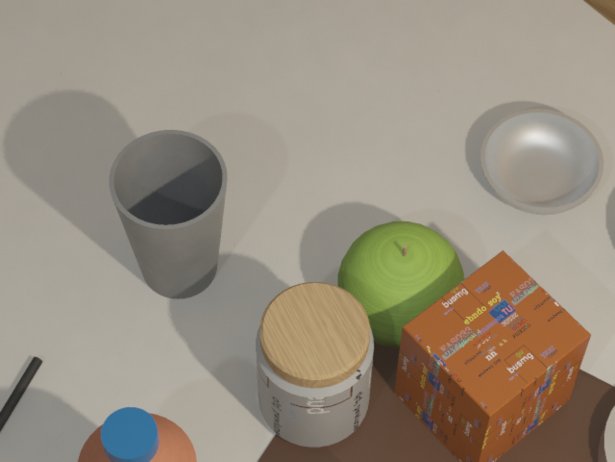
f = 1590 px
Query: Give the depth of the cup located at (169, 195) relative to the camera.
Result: 104.8 cm
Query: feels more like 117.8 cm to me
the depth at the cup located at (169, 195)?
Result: 104.8 cm
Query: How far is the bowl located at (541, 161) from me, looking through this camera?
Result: 111.4 cm
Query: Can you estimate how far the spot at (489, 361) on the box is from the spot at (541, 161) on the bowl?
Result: 22.8 cm
